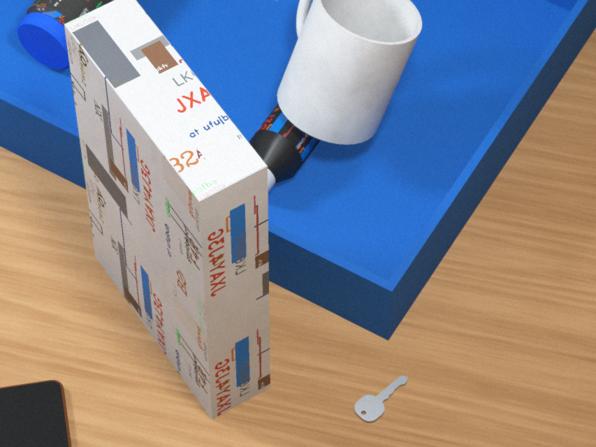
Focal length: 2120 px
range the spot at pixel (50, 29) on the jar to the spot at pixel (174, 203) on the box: 0.4m
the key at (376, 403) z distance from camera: 1.7m
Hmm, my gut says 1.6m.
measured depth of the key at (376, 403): 1.7m
